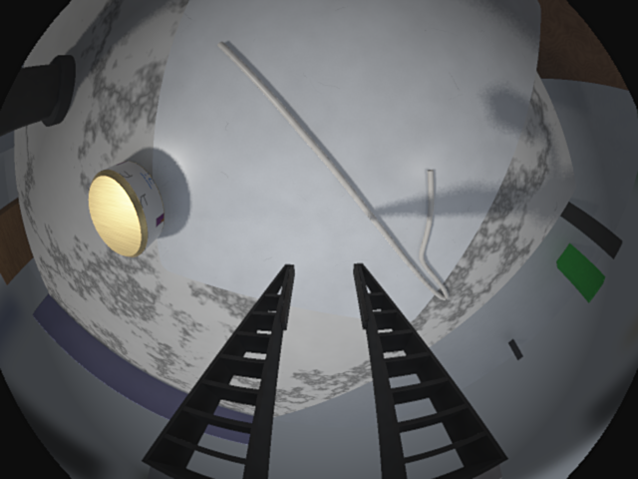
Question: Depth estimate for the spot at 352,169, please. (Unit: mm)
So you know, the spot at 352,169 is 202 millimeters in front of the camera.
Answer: 202 millimeters

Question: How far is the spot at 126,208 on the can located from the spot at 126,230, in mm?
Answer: Roughly 31 millimeters

